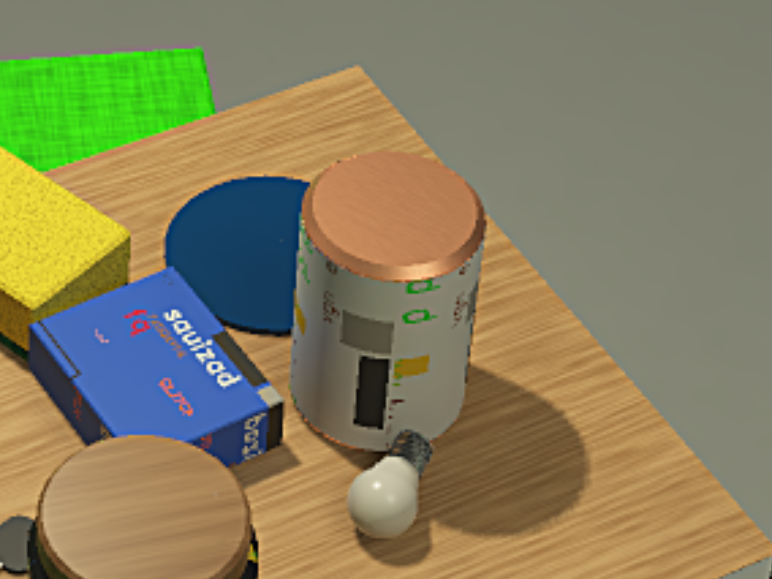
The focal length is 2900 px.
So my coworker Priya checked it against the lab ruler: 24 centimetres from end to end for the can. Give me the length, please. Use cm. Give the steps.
Real span = 24.0 cm, as given
There's nothing to calculate: the length is 24.0 cm.
